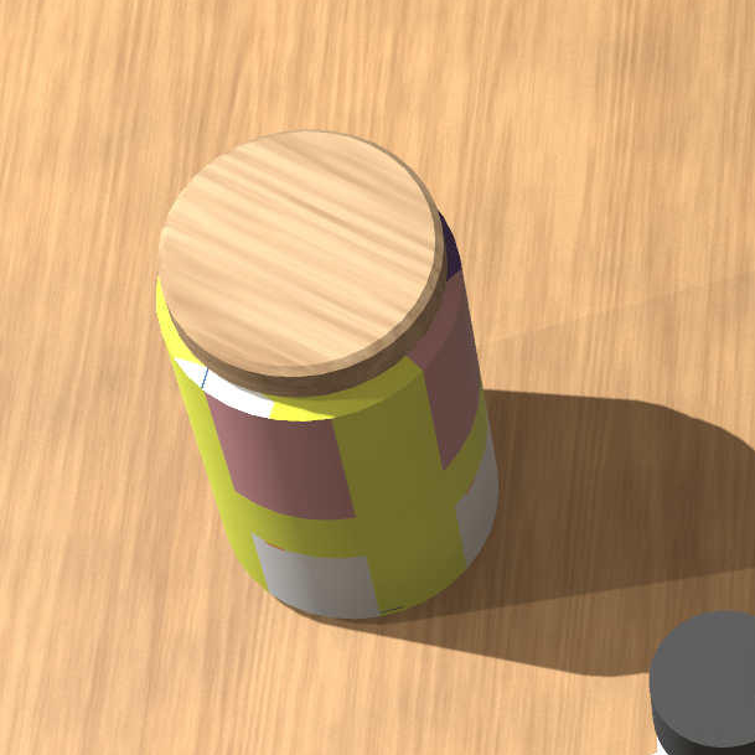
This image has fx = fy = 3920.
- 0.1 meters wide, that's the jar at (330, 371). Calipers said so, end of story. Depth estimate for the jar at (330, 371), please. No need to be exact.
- ~1.27 meters
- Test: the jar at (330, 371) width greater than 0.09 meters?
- Yep
